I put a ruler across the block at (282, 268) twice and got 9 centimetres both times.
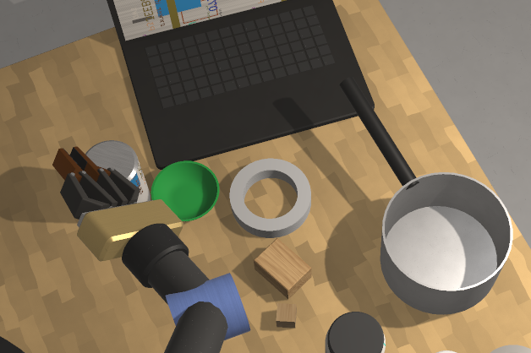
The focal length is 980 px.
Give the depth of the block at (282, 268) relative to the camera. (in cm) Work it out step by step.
Physical size ≈ 9.0 cm, as given
Endpoints: (263, 250), (302, 285)
Apparent size = √((302 − 263)² + (285 − 250)²) = 52 px
Depth = focal length × physical size / apparent size = 980 × 9.0 / 52 = 169.6 cm
